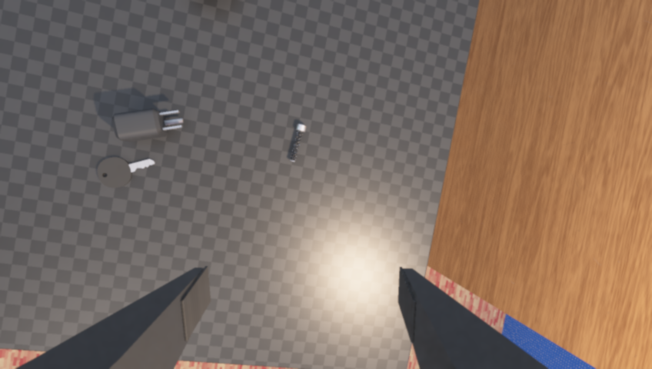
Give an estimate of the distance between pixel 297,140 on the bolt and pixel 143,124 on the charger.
133 millimetres.
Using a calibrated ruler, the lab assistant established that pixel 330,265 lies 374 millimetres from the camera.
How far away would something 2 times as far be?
748 millimetres.
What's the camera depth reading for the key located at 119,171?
325 millimetres.
